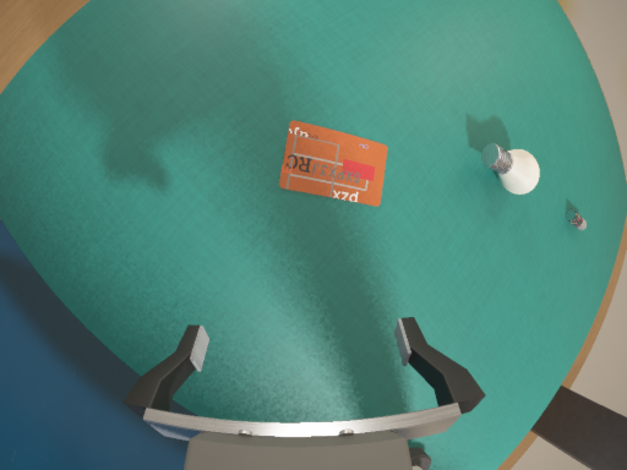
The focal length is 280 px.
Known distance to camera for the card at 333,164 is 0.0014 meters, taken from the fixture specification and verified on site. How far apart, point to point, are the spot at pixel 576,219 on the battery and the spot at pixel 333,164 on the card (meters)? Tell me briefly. Somewhere around 0.43 meters.
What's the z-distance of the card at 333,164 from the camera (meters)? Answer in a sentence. About 0.218 meters, going by the photo. Is 0.0014 meters a typo?
